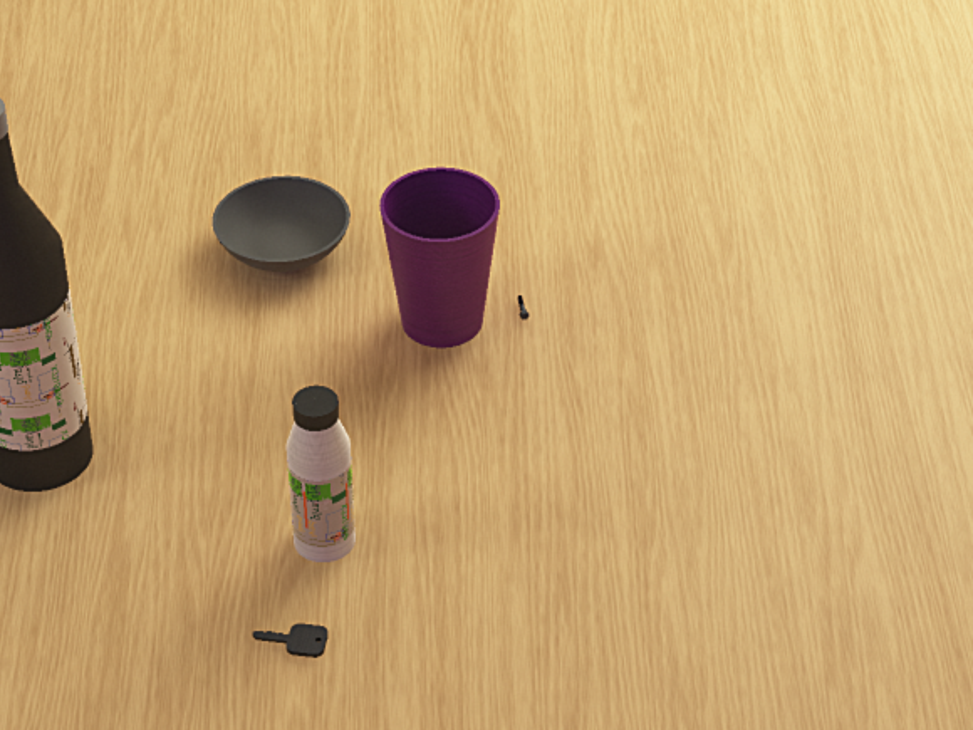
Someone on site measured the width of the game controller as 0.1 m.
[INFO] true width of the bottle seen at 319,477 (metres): 0.04
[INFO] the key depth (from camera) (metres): 1.67
